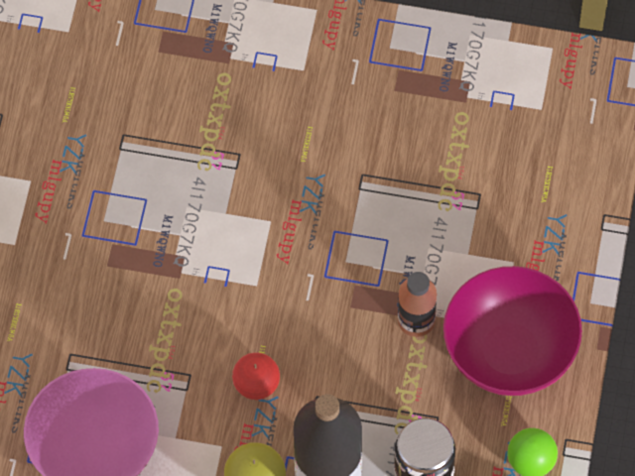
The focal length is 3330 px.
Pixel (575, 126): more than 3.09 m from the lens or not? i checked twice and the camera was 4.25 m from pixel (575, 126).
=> Yes.
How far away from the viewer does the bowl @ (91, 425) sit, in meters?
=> 4.08 m.
